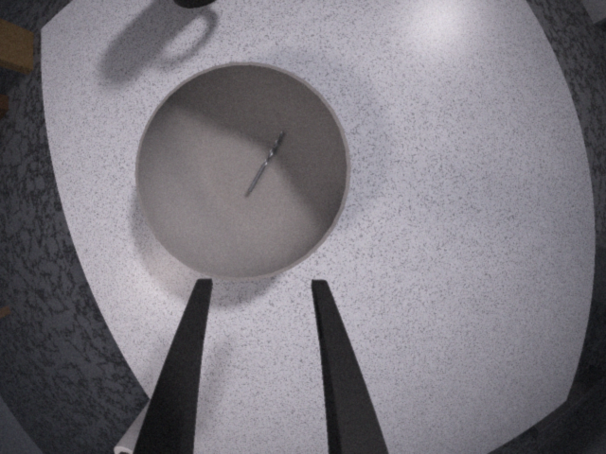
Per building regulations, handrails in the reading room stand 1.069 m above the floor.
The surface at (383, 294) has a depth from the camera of 0.261 m.
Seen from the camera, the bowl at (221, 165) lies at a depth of 0.24 m.
